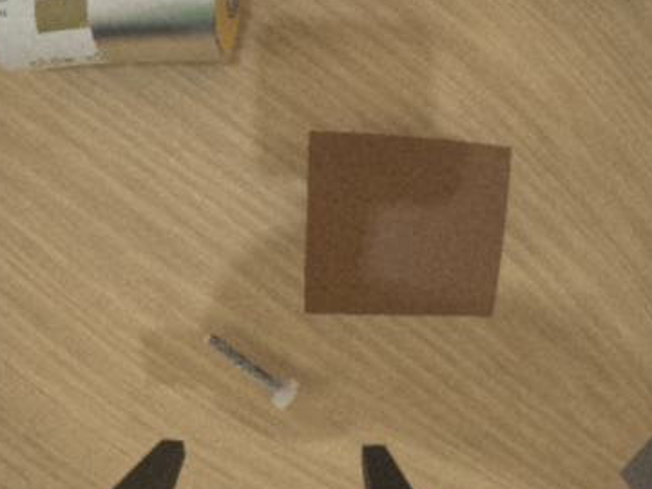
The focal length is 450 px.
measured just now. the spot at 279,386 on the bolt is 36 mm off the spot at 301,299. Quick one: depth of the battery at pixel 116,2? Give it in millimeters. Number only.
107
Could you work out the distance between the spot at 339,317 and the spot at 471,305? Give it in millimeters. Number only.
65
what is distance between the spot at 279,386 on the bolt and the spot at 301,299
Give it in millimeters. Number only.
36
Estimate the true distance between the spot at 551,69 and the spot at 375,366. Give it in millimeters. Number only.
144
